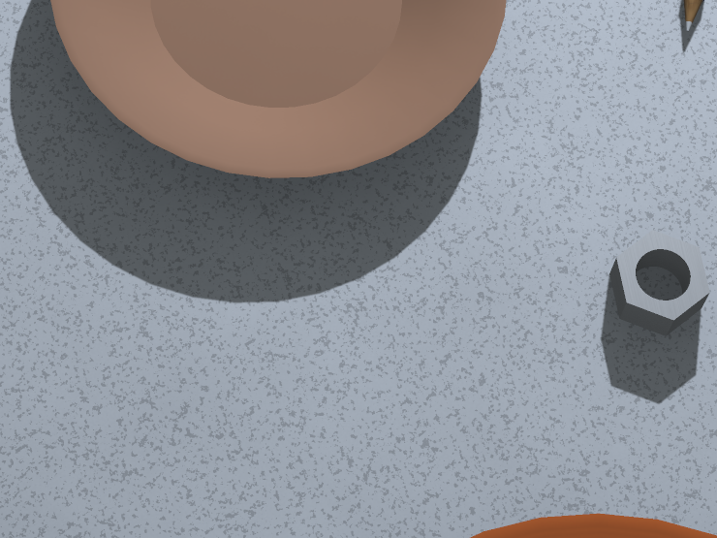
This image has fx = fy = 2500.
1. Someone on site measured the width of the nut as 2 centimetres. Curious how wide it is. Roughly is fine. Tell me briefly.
2 centimetres
